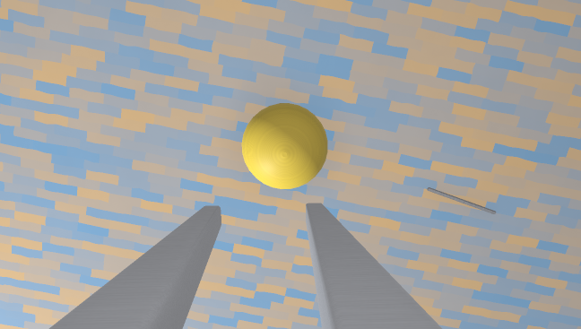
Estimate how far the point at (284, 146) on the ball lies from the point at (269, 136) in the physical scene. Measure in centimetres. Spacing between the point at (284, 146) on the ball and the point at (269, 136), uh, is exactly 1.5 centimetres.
1.5
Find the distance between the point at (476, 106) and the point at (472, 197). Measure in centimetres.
9.5
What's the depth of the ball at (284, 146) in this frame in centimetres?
29.6
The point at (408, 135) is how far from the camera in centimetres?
37.3
